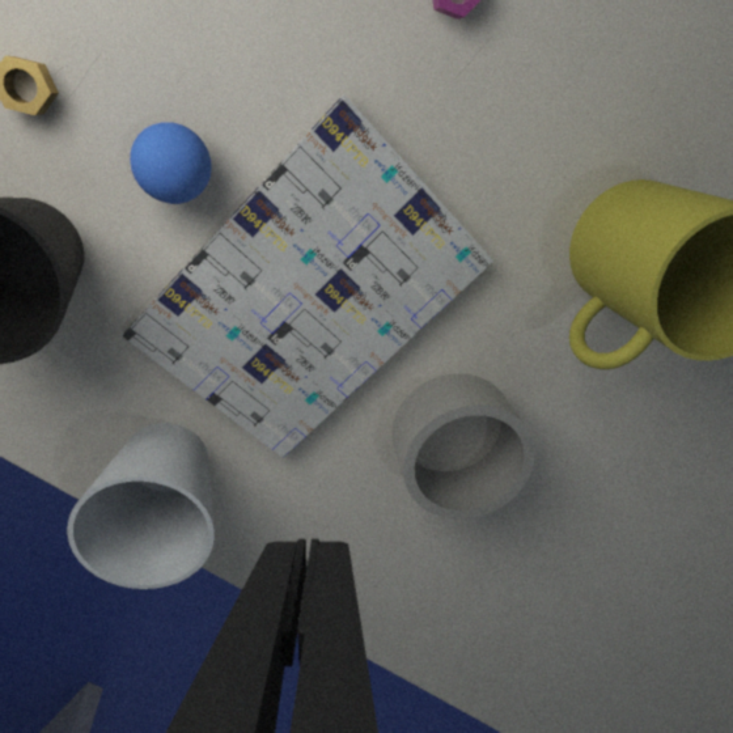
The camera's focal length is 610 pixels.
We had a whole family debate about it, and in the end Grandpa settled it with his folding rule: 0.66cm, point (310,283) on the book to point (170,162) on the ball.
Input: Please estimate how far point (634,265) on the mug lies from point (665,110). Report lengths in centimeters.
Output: 12cm
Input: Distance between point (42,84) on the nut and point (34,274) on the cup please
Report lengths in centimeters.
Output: 10.9cm
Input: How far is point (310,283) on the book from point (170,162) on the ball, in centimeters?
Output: It looks closer to 10.8cm, so I'd double-check that 0.66cm.
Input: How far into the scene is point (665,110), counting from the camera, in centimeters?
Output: 37.6cm
